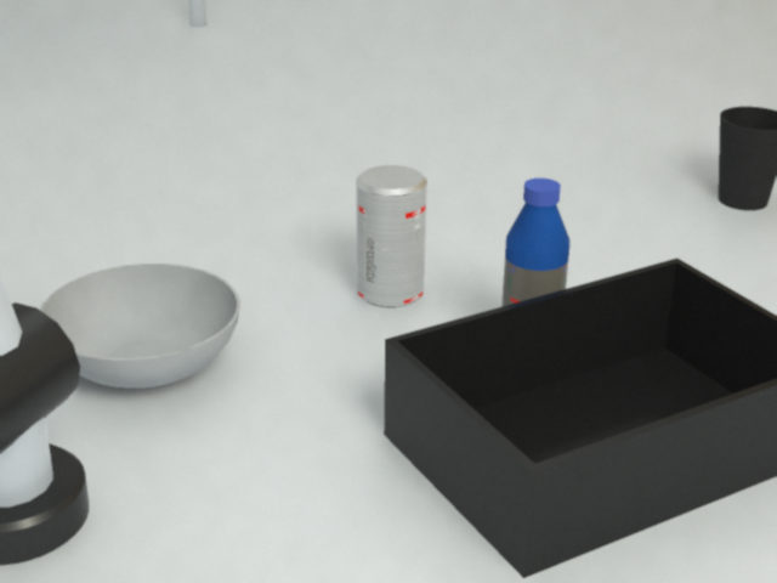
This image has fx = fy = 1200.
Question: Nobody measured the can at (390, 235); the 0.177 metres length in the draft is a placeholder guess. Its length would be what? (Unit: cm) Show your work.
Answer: Distance ≈ 112.7 cm
Opposite edges: (391, 165), (391, 306)
Span in pixels = 306 - 165 = 141 px
Actual span = distance × span in pixels / focal length = 112.7 × 141 / 1200 = 13.2 cm
